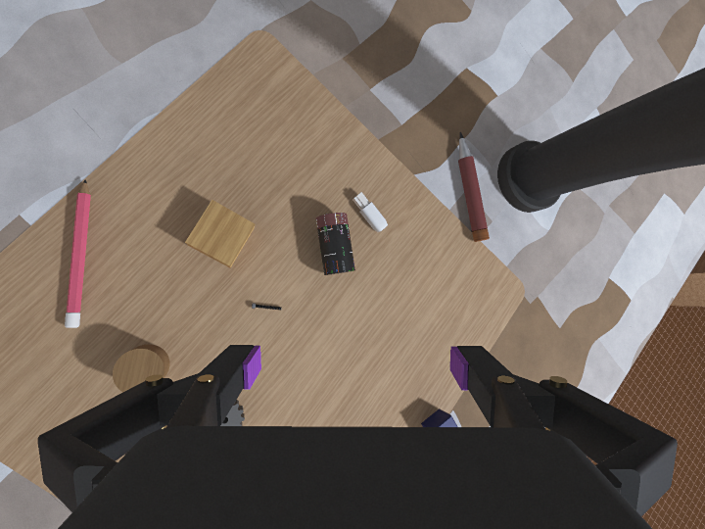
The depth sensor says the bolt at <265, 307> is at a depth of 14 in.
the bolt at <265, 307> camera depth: 14 in
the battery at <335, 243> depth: 14 in
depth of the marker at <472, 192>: 17 in
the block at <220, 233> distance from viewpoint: 13 in
